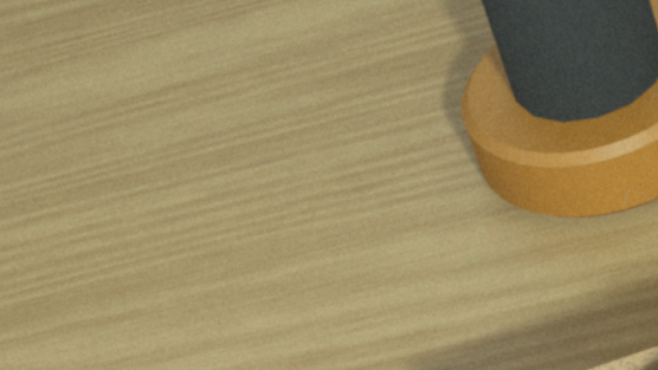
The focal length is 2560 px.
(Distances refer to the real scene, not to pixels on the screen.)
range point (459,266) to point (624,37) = 5 inches
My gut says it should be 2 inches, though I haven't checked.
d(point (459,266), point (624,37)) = 5 inches
